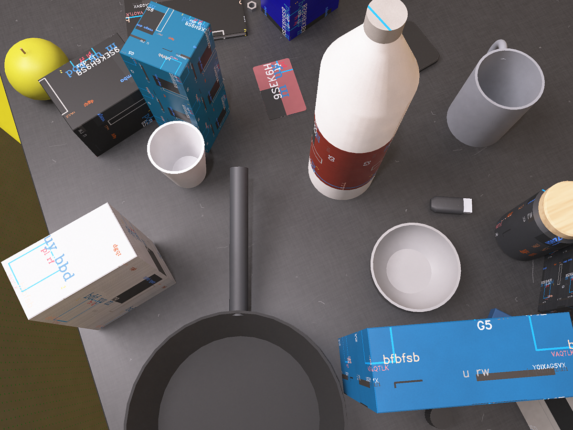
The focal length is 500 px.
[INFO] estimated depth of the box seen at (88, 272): 450 millimetres
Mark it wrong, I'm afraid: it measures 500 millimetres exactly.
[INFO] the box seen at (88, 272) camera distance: 500 millimetres
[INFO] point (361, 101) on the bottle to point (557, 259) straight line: 387 millimetres
